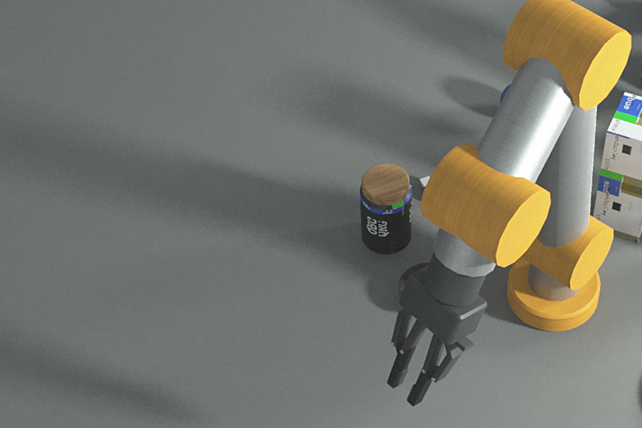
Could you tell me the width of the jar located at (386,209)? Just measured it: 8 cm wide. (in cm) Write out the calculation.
Real span: about 8.0 cm (as stated)
So the width is 8.0 cm.
